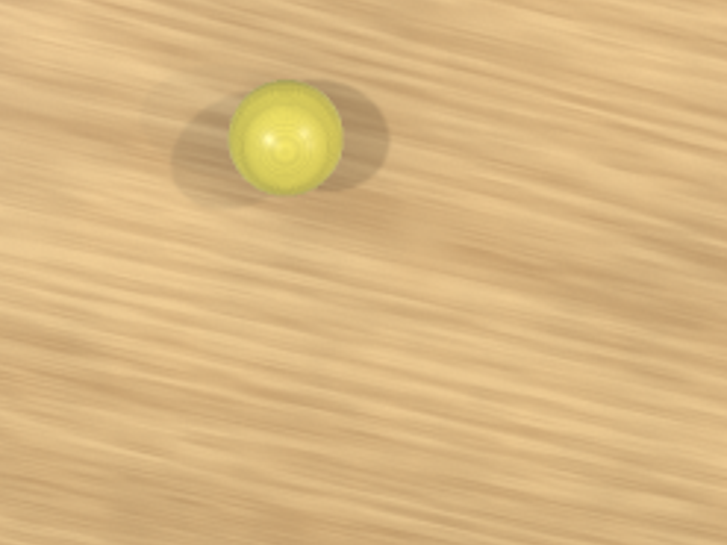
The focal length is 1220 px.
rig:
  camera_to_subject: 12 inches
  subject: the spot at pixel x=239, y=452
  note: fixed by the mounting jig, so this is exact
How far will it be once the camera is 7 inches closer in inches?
5 inches
